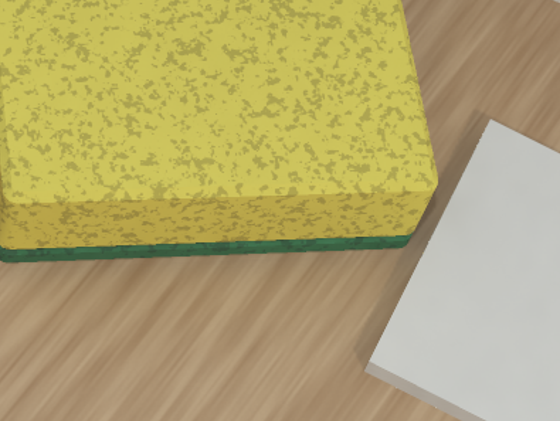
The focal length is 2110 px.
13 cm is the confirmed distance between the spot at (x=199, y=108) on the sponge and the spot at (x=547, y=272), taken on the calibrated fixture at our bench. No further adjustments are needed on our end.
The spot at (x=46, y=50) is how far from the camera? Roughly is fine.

The depth is 66 cm.

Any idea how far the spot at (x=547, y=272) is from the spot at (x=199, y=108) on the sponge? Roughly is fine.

Based on your figure, 13 cm.

